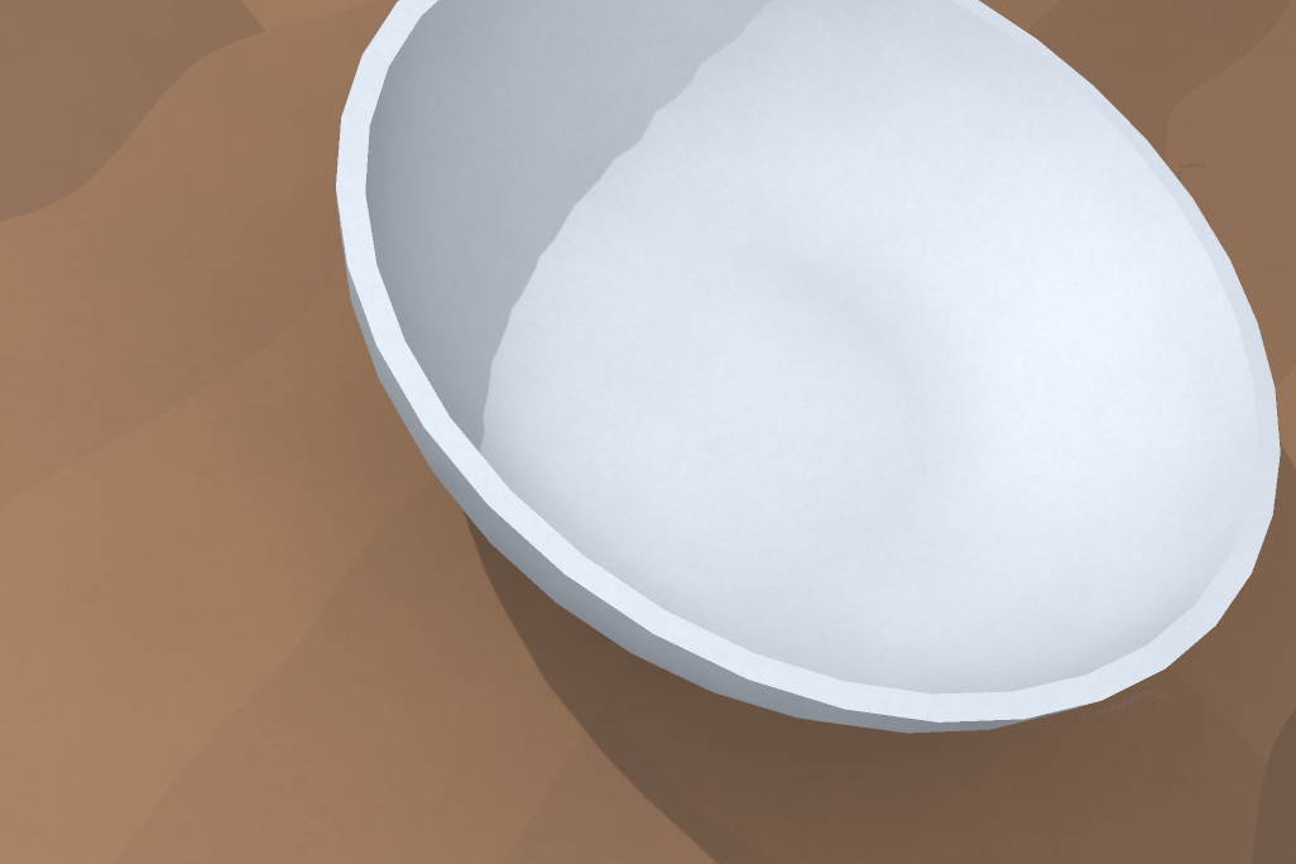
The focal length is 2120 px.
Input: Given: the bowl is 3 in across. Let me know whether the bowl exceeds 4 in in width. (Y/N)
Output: N
